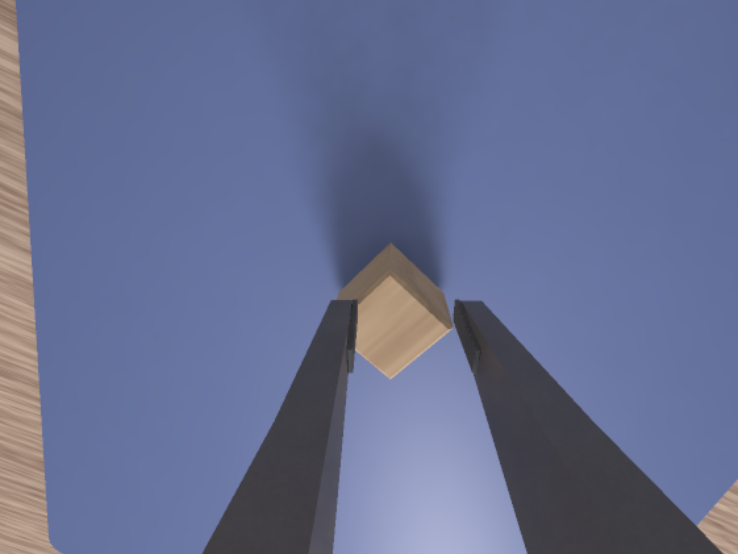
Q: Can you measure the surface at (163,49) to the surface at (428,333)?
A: 5.2 in
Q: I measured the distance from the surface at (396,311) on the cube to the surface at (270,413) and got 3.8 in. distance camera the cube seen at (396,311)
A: 4.9 in
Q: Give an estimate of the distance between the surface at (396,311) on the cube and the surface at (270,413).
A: 3.8 in
